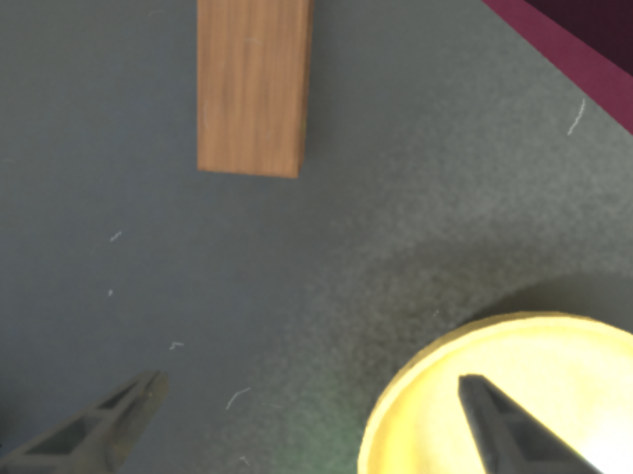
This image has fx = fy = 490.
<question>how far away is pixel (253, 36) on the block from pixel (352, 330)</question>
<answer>0.115 m</answer>
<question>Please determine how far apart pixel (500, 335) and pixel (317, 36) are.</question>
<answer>0.127 m</answer>
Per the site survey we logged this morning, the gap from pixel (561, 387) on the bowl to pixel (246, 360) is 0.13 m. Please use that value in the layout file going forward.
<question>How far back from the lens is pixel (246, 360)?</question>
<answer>0.203 m</answer>
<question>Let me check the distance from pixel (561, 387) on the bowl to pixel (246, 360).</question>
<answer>0.13 m</answer>
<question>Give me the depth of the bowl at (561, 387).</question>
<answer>0.198 m</answer>
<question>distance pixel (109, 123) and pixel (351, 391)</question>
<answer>0.139 m</answer>
